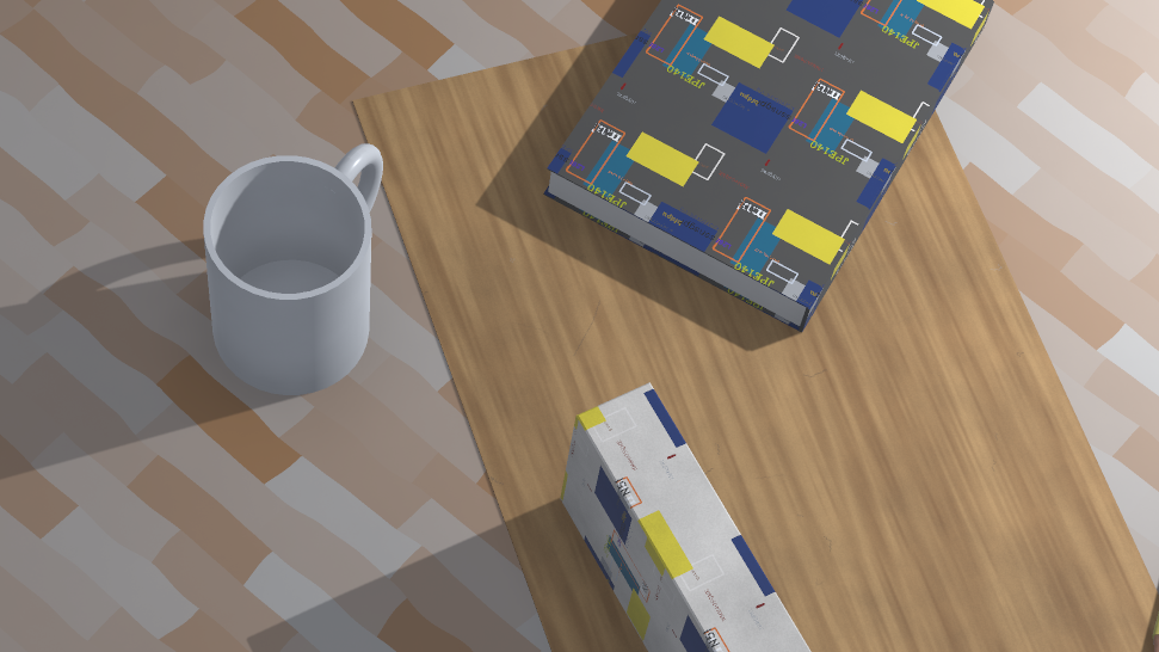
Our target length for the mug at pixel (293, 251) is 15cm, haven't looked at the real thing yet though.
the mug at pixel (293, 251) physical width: 7cm.
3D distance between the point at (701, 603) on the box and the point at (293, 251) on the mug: 28cm.
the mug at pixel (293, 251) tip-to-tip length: 11cm.
